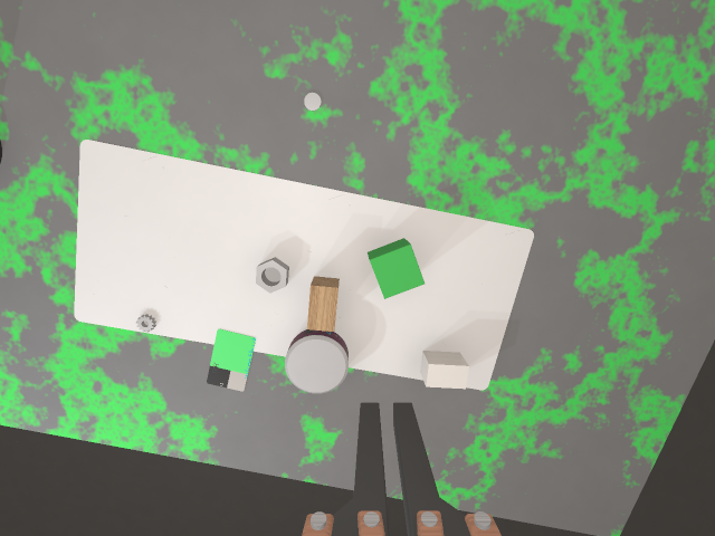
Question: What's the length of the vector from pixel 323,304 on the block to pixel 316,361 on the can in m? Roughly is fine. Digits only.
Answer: 0.08

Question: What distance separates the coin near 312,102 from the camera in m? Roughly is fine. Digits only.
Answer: 0.45

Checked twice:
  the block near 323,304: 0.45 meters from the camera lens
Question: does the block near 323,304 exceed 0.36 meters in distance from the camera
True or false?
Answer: true

